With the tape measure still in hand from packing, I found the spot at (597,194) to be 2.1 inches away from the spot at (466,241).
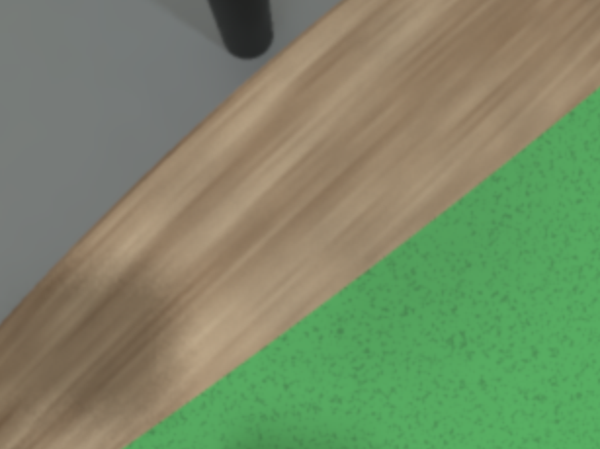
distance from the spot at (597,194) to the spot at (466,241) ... 2.1 inches.
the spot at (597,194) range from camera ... 7.2 inches.
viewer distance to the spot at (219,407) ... 7.1 inches.
